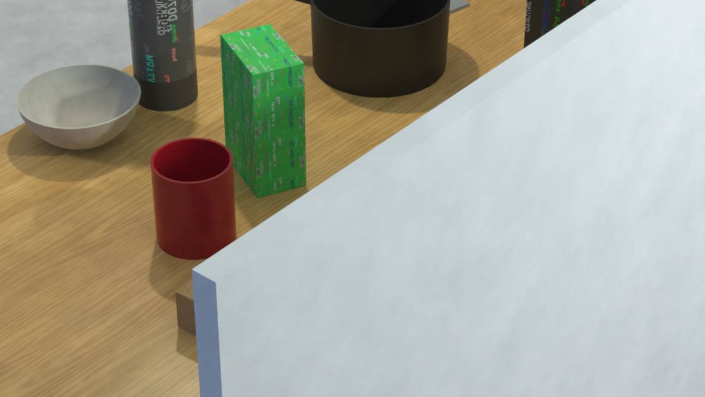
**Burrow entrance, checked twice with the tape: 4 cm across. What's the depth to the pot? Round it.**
212 cm

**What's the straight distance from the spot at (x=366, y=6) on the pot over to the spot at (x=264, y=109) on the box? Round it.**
39 cm

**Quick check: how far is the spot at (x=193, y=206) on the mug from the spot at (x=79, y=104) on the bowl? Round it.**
33 cm

